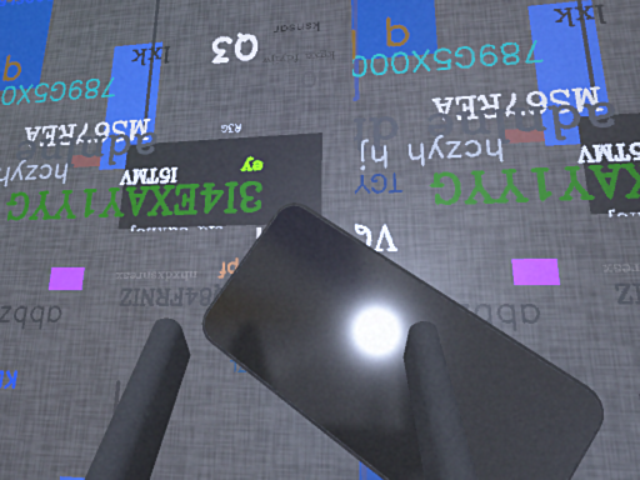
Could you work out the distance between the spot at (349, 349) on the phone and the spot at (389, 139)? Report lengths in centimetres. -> 9.7
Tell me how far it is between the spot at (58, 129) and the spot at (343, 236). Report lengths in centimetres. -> 16.7
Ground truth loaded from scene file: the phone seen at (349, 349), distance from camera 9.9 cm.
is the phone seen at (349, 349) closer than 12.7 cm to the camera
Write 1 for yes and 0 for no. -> 1
